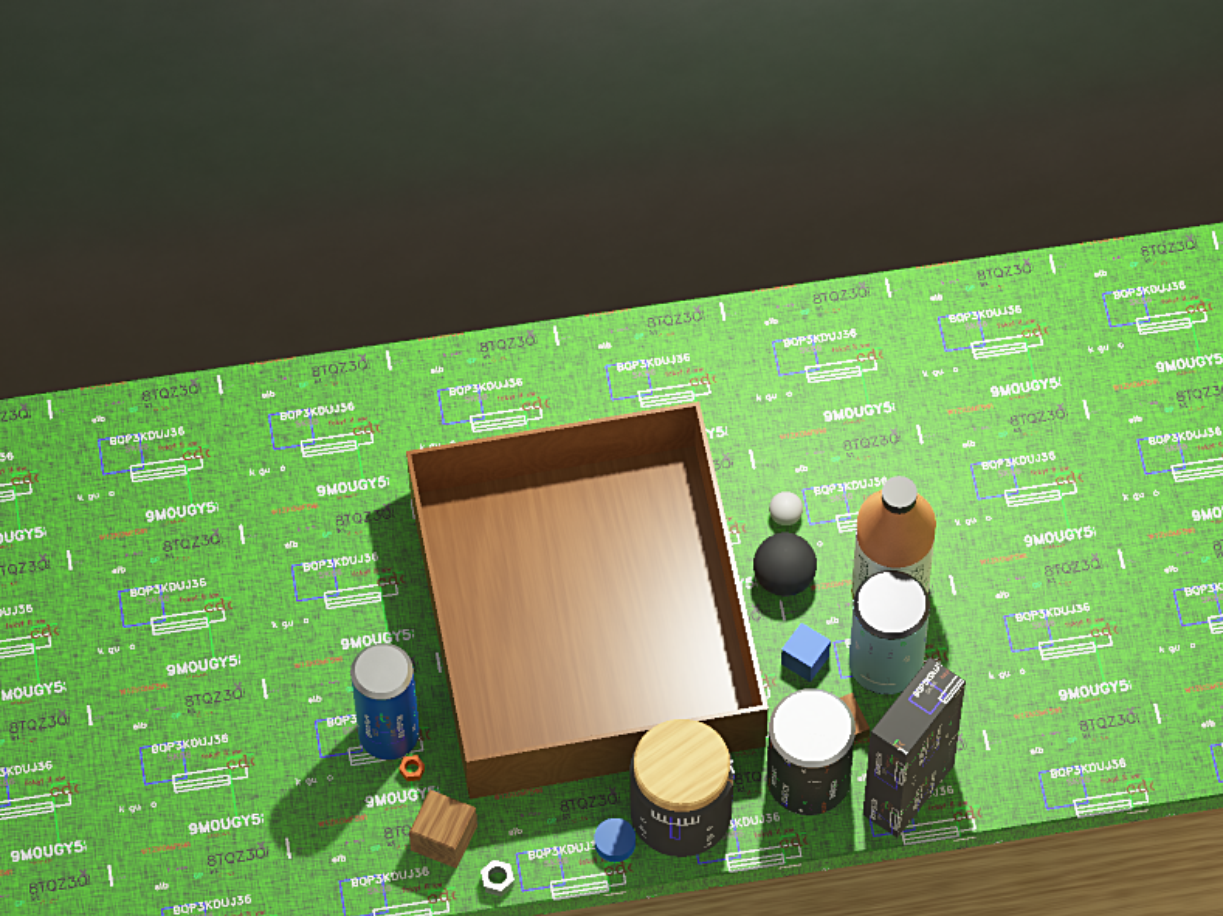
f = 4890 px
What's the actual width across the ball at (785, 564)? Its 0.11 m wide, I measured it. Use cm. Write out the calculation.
Real span = 11.0 cm, as given
There's nothing to calculate: the width is 11.0 cm.
